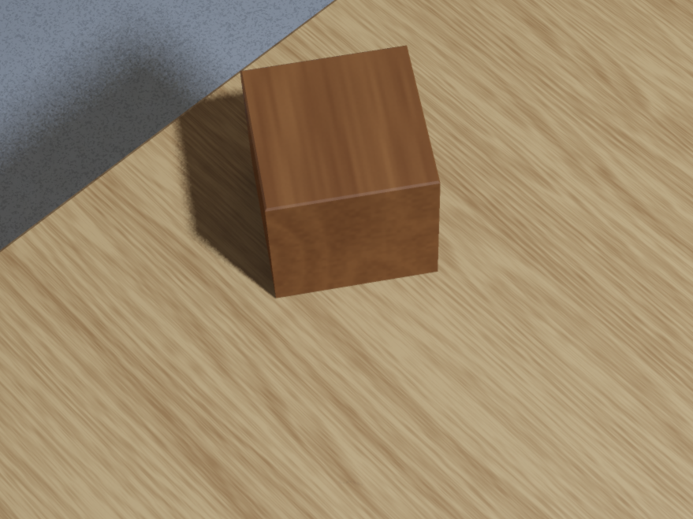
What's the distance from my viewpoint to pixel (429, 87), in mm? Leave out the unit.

624

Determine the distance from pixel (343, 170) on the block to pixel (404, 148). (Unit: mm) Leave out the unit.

20

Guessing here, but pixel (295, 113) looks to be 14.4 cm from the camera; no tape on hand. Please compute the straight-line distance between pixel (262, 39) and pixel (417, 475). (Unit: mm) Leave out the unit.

1276

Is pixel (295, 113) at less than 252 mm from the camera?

nope

